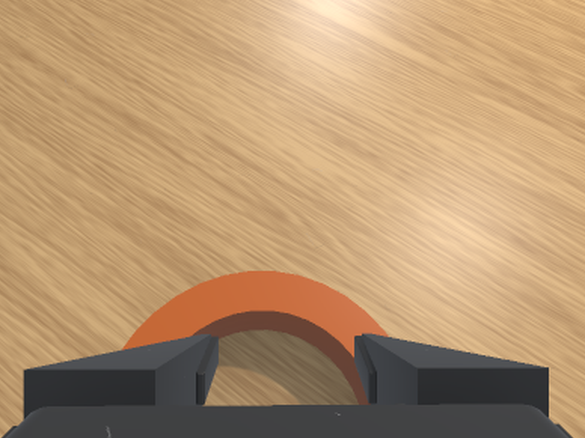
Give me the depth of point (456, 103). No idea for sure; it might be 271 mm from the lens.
268 mm

